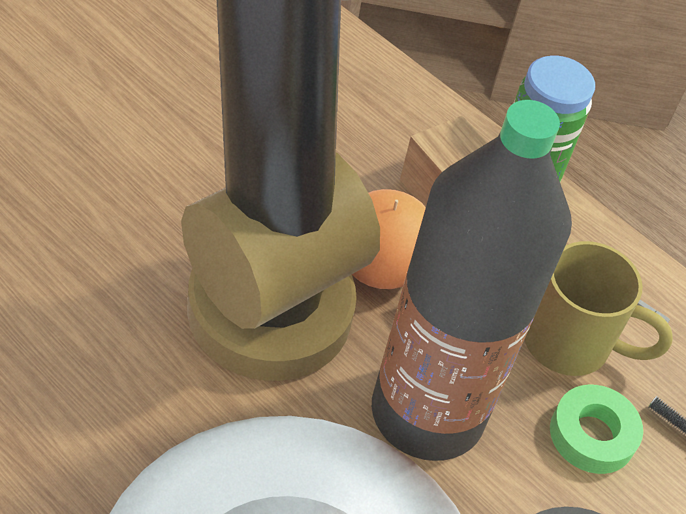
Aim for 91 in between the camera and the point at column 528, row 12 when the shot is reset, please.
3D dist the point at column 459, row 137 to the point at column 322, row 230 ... 9 in
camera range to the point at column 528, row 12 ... 80 in
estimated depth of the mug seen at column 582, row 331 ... 35 in
